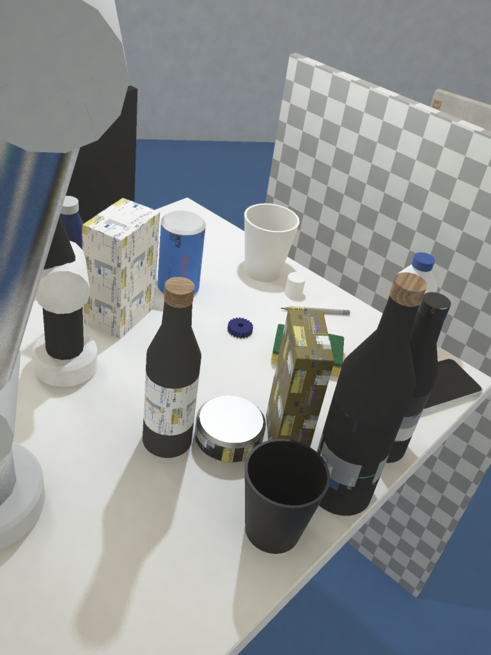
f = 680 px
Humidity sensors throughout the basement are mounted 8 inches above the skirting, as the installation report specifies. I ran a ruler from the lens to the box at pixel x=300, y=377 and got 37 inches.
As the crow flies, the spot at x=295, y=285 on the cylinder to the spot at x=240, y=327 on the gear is 7 inches.
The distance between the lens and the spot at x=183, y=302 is 35 inches.
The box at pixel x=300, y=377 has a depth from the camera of 37 inches.
